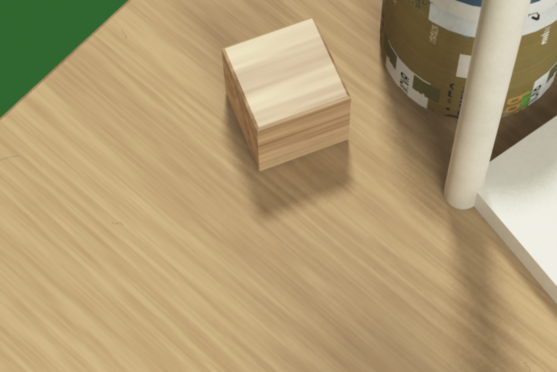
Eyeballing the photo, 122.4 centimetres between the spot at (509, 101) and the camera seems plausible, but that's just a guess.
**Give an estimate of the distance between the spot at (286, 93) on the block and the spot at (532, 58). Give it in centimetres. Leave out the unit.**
10.2

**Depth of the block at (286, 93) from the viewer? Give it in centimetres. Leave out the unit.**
66.1

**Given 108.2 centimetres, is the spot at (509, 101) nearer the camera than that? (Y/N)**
Y

